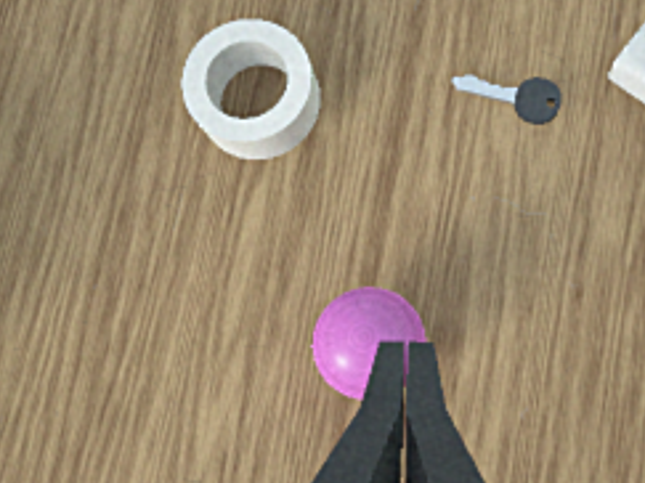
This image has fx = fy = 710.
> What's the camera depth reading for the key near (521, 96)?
27.8 cm
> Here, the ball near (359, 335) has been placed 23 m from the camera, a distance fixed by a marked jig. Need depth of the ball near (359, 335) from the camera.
Roughly 22.9 cm. The 23 m figure must have the wrong number or unit.
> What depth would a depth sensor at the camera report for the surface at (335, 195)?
28.5 cm
